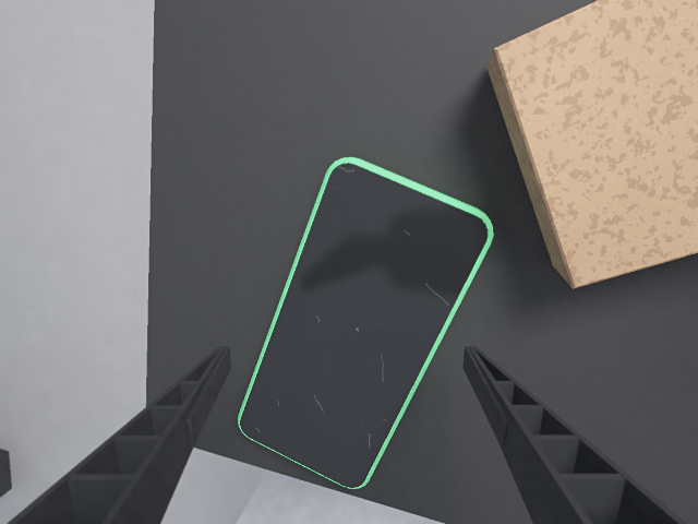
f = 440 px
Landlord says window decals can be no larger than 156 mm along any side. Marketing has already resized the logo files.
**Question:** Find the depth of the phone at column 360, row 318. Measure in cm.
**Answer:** 18.9 cm from the camera.

